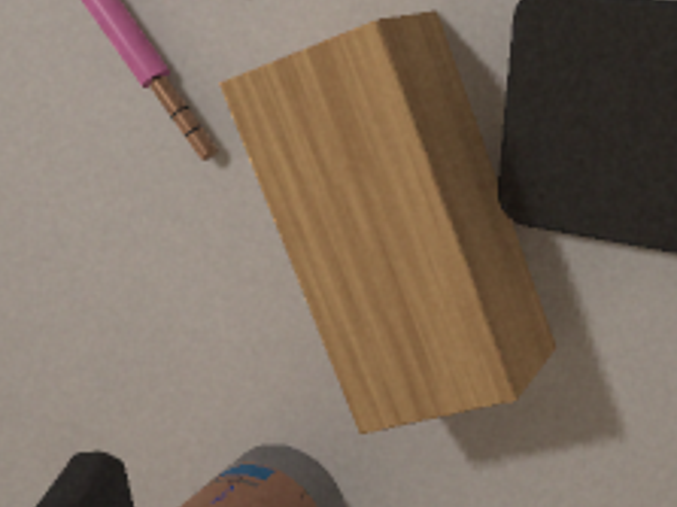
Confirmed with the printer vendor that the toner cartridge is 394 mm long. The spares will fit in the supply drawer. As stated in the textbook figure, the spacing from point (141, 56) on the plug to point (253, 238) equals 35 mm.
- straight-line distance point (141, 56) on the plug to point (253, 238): 35 mm.
